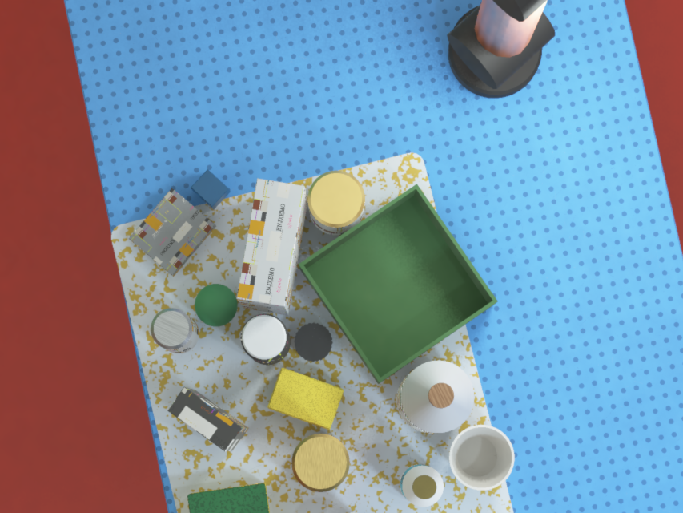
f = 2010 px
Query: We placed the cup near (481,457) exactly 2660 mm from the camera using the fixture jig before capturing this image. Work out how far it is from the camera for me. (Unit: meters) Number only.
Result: 2.66
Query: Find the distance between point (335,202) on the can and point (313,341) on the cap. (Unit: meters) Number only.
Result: 0.2
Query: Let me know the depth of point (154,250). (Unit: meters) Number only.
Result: 2.66
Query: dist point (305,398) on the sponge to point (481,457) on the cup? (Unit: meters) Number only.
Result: 0.25
